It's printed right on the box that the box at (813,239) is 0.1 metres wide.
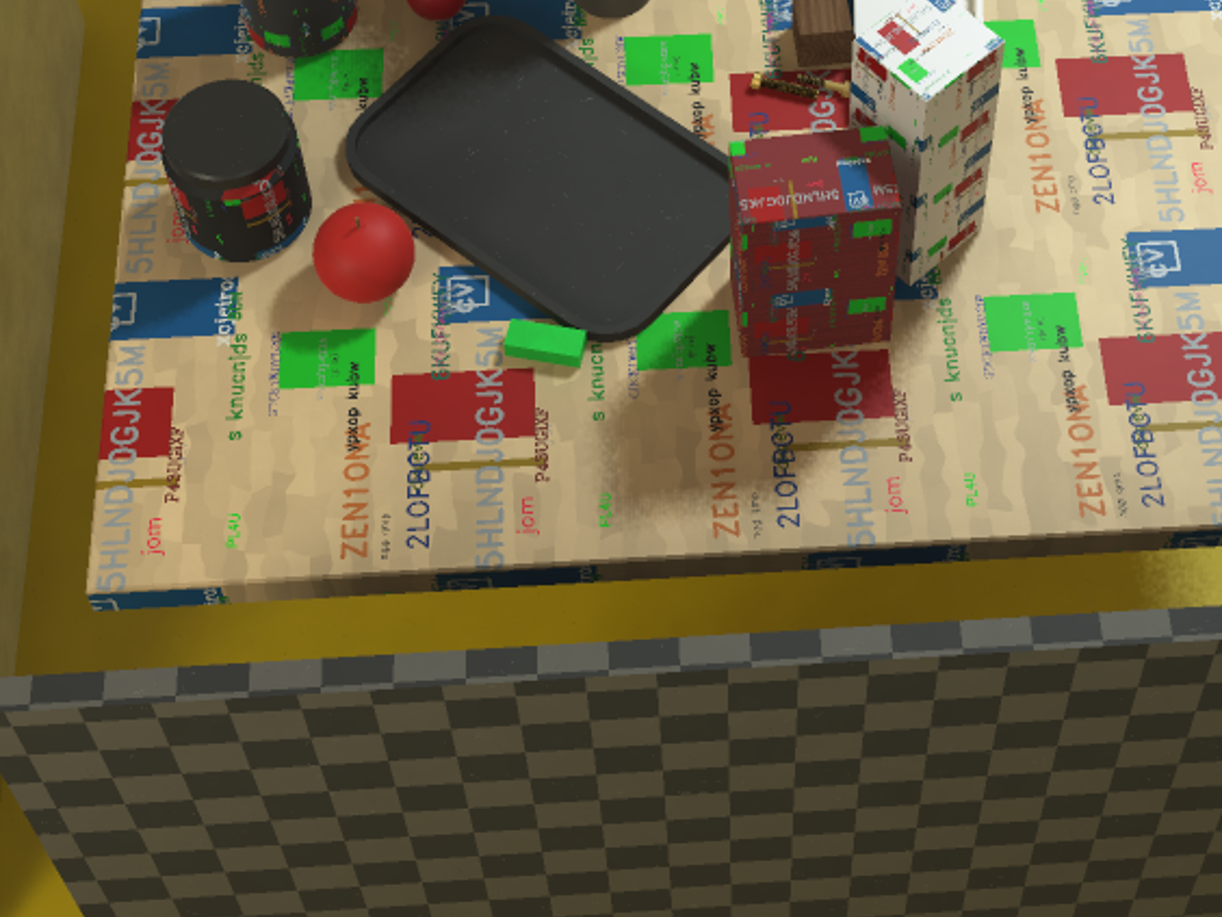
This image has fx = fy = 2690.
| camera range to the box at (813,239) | 1.6 metres |
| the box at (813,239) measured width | 0.1 metres |
